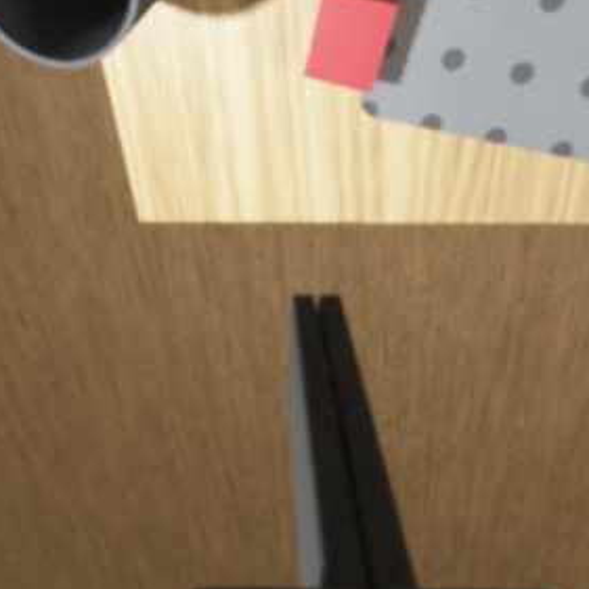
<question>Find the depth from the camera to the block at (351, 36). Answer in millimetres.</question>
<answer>Close to 316mm.</answer>
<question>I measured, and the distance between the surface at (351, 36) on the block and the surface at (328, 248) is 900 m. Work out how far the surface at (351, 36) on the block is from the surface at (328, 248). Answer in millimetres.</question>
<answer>It looks closer to 903mm, so I'd double-check that 900 m.</answer>
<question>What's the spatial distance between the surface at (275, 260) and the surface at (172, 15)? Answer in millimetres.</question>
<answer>The distance is about 914mm.</answer>
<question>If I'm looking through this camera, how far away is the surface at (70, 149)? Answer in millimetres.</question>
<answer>That's 1154mm.</answer>
